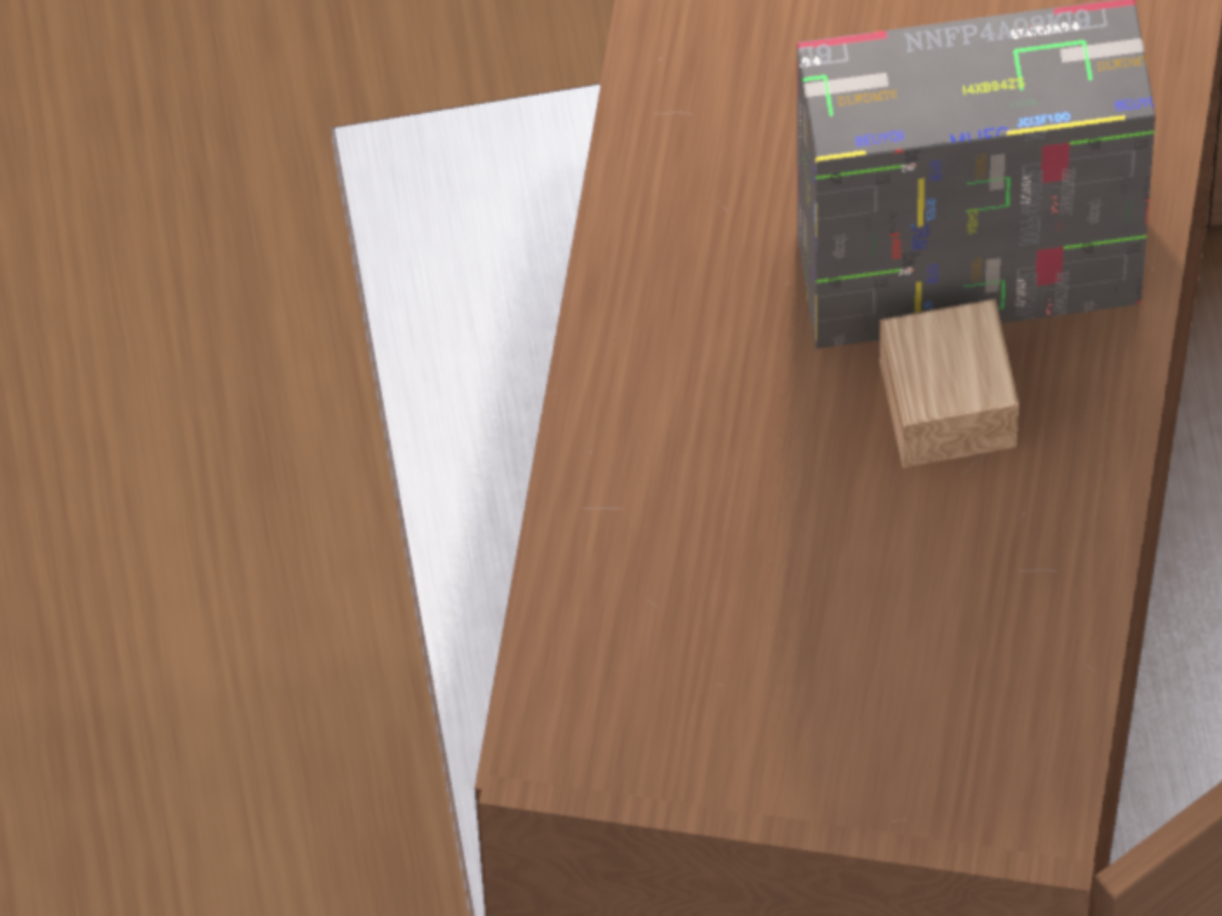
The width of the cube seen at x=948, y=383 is 0.06 m.
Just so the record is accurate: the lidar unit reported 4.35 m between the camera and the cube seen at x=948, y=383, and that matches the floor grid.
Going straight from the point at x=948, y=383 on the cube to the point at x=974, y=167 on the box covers 0.13 m.
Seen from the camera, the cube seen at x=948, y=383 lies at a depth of 4.35 m.
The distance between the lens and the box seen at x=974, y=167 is 4.26 m.
